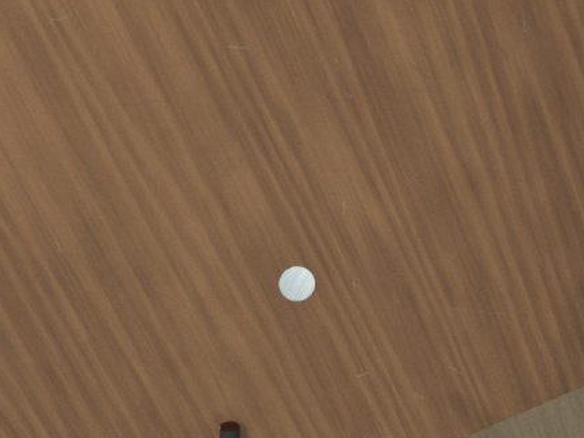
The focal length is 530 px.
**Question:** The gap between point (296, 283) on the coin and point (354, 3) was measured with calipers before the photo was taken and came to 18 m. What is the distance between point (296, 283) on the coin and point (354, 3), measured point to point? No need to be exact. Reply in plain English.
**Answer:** Roughly 18 cm. The 18 m figure must have the wrong number or unit.

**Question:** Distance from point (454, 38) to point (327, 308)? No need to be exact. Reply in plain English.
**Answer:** Roughly 19 cm in a straight line.

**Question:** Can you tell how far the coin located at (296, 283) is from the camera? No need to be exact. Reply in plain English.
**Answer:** Roughly 36 cm from the viewpoint.

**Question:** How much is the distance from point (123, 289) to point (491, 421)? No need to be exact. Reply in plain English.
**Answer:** 28 cm

